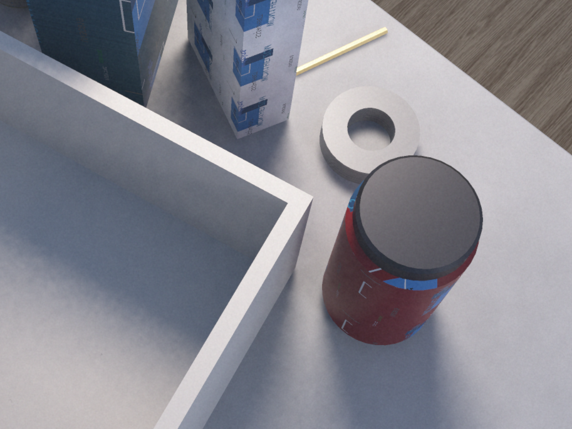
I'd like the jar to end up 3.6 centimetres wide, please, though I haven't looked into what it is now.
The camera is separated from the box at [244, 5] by 51.9 centimetres.
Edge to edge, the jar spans 6.7 centimetres.
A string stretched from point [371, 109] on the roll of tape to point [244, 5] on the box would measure 17.3 centimetres.
